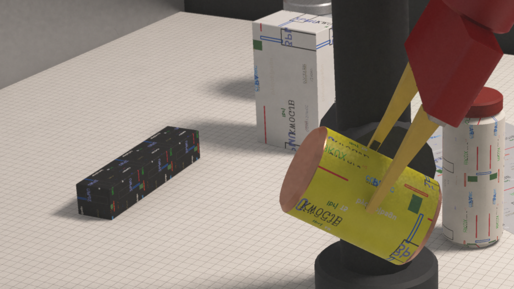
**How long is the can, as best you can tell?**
About 125 mm

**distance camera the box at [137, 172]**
About 1424 mm

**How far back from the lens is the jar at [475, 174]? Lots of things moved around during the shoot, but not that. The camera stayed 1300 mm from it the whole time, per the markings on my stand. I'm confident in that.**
1300 mm

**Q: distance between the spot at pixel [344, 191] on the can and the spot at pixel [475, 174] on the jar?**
About 308 mm

